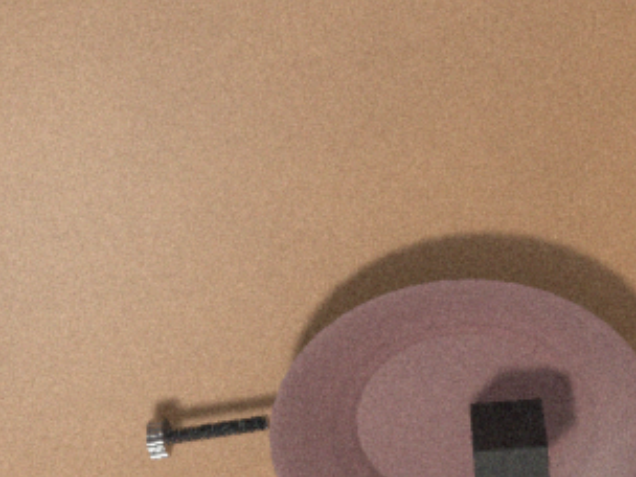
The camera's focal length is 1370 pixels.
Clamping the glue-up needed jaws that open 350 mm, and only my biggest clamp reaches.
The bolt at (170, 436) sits 512 mm from the camera.
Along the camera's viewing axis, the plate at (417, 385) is 501 mm out.
